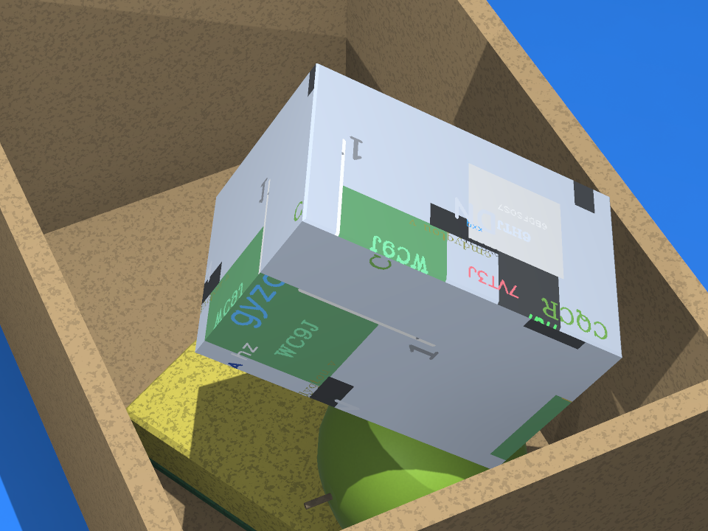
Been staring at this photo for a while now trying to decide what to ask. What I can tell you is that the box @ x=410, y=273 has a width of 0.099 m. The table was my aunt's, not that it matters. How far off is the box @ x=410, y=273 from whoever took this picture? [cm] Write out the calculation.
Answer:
True size ~ 9.9 cm (given)
Opposite edges: (356, 415), (482, 139)
Apparent size = sqrt((482 - 356)**2 + (415 - 139)**2) = 303 px
Focal length ~ 1740 px
Distance = focal length * true size / apparent size = 1740 * 9.9 / 303 = 56.9 cm
